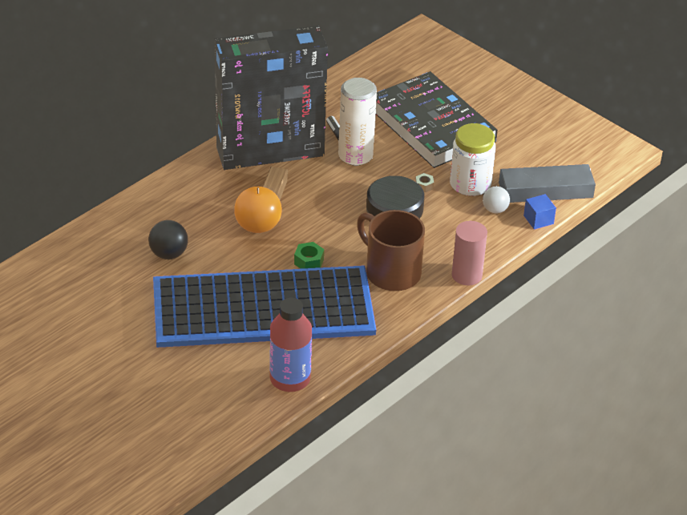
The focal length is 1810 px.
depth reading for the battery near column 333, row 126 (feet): 9
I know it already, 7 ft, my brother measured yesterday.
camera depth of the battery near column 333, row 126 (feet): 7
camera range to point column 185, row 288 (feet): 6
